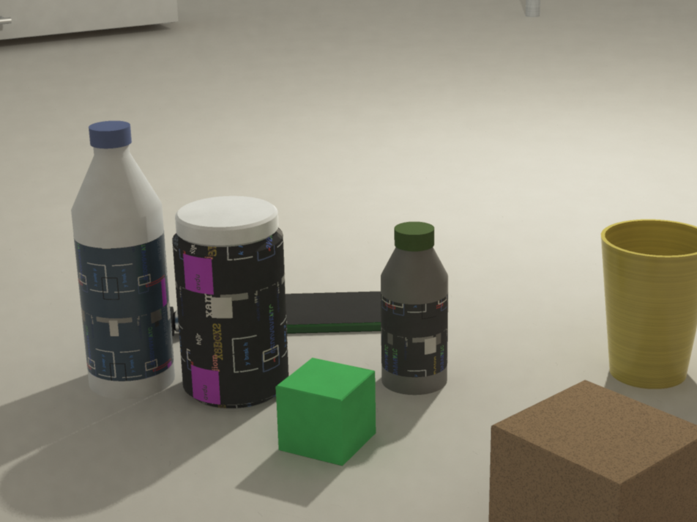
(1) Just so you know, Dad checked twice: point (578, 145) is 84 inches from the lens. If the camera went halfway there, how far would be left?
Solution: 42 inches.
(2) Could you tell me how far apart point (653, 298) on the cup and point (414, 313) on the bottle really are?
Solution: 9.3 inches.
